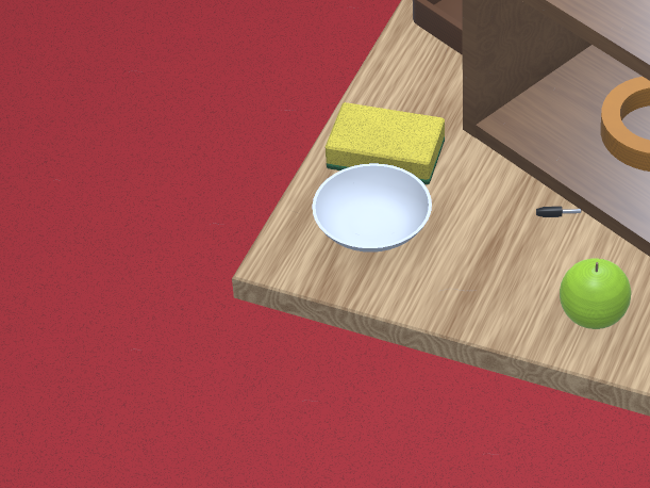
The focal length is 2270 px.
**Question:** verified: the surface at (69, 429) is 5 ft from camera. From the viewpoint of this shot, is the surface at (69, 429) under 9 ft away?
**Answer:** Yes

